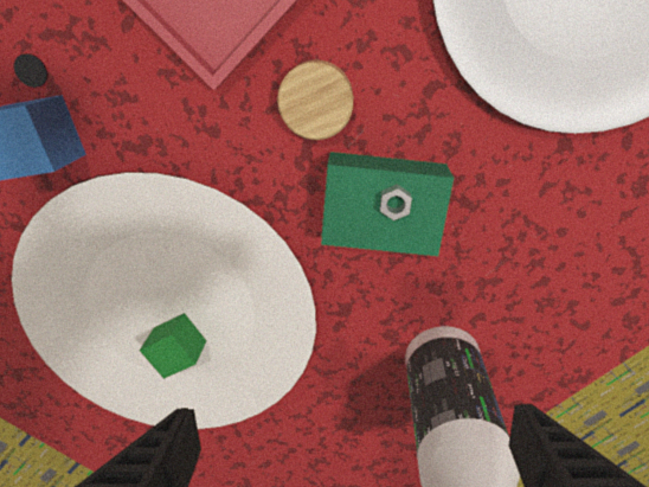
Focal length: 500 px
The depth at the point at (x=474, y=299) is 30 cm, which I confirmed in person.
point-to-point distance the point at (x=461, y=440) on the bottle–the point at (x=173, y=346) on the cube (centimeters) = 17
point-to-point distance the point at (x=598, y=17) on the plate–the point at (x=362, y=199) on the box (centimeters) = 14
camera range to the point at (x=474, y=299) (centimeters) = 30
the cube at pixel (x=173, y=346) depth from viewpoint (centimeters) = 30
